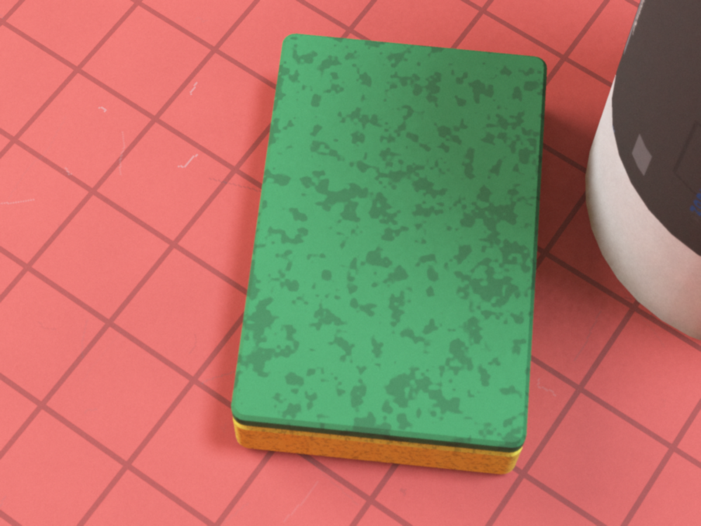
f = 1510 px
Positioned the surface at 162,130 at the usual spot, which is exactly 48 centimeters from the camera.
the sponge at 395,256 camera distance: 43 centimeters
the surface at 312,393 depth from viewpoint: 41 centimeters
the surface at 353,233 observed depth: 43 centimeters
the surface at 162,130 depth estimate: 48 centimeters
